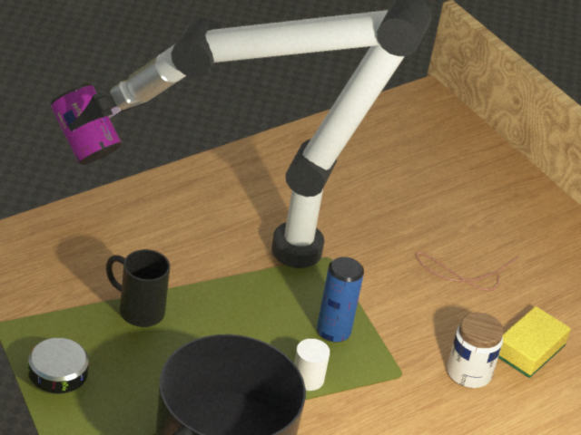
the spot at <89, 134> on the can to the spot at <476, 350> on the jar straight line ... 0.69 metres
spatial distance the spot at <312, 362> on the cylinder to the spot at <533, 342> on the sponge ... 0.36 metres
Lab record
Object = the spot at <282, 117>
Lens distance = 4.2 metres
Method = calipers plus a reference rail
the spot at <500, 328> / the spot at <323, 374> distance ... 0.27 metres
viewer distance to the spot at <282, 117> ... 4.2 metres
